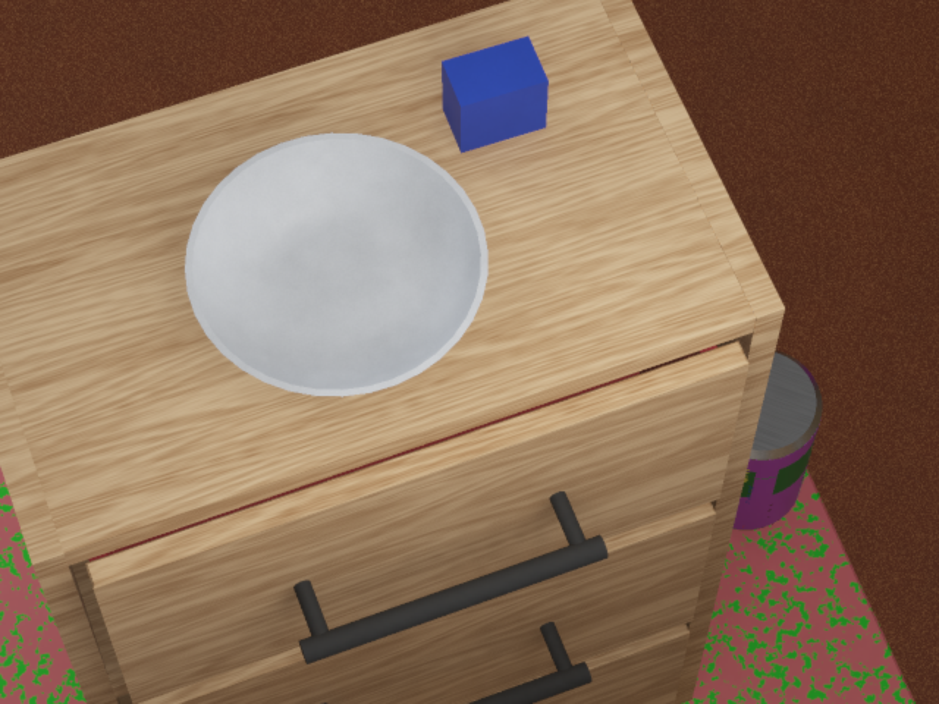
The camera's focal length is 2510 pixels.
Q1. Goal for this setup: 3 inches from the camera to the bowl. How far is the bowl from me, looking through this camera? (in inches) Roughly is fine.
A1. approx. 42 inches

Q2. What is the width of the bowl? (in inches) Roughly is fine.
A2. approx. 5 inches

